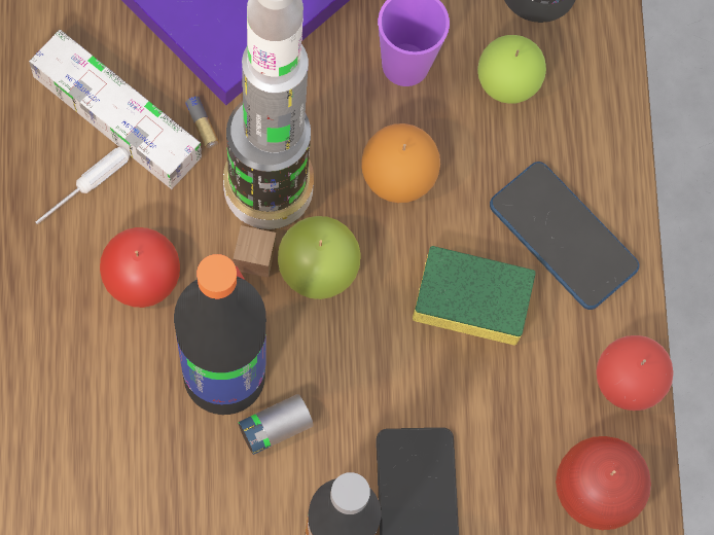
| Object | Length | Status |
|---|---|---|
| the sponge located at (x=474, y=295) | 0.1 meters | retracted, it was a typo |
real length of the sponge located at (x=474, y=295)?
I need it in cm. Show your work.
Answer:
Depth ≈ 158.0 cm
Endpoints: (420, 282), (526, 308)
Size in pixels = √((526 - 420)² + (308 - 282)²) = 109 px
Focal length ≈ 1720 px
True size = depth × size in pixels / focal length = 158.0 × 109 / 1720 = 10.0 cm
